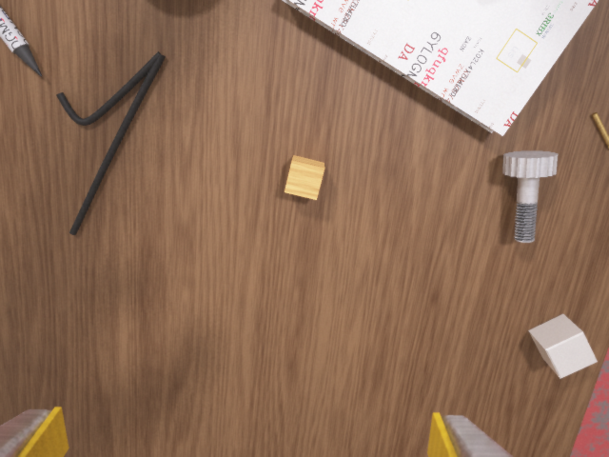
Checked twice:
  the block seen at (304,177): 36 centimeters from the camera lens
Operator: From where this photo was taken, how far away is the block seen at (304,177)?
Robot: 36 centimeters
